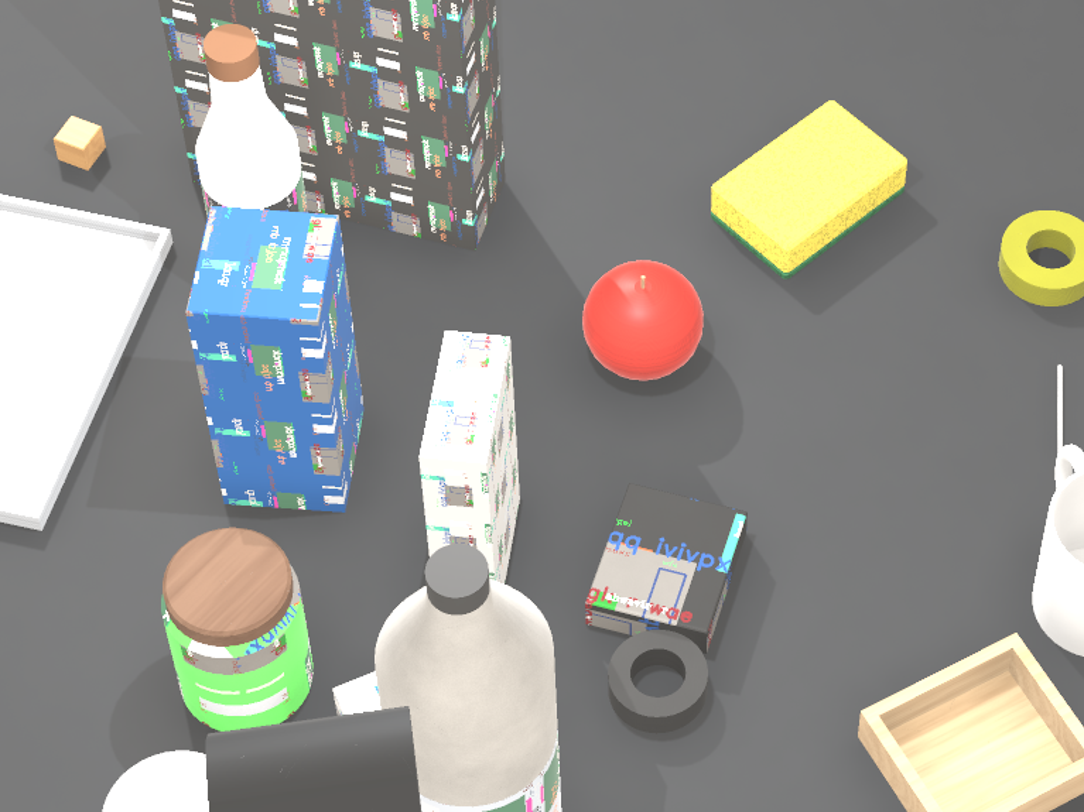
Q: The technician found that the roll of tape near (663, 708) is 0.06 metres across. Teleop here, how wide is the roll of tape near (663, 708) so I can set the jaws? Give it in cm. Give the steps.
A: Actual size: about 6.0 cm (your figure)
Answer: 6.0 cm
